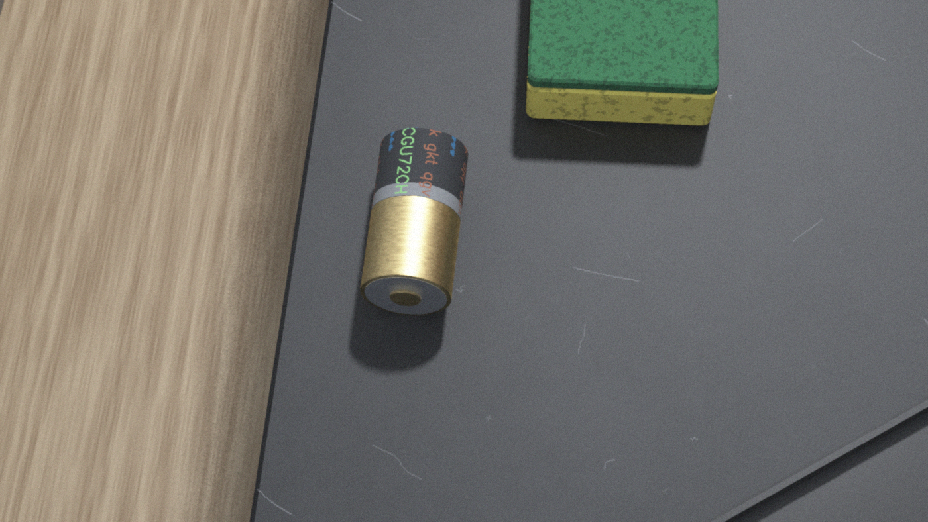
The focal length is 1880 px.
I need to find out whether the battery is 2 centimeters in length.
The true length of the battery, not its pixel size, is 6.8 centimeters.
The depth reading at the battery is 66.7 centimeters.
